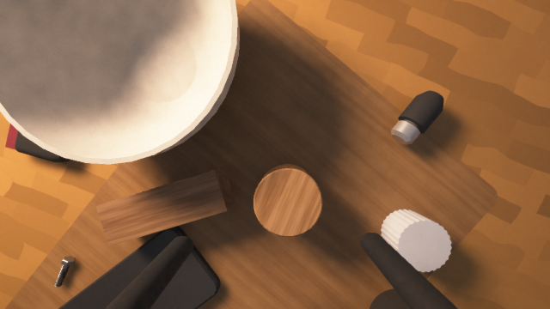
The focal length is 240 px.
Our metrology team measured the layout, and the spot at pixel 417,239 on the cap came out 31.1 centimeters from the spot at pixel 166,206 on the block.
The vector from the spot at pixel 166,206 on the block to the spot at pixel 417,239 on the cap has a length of 31.1 centimeters.
